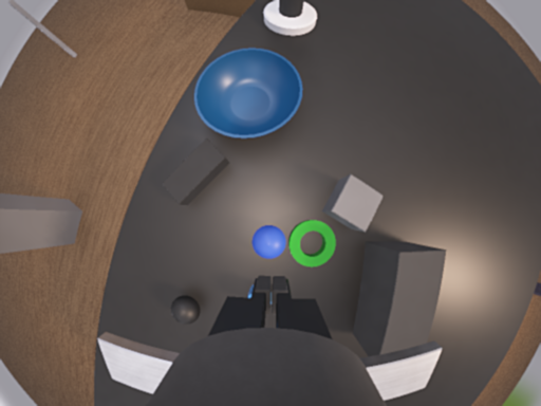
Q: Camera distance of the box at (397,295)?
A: roughly 18.9 centimetres
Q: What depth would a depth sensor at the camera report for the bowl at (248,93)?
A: roughly 28.5 centimetres
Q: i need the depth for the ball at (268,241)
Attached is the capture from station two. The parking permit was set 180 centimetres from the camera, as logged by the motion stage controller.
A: roughly 24.1 centimetres
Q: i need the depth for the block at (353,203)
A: roughly 23.4 centimetres
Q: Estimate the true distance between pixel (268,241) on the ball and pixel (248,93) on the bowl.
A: roughly 20.2 centimetres
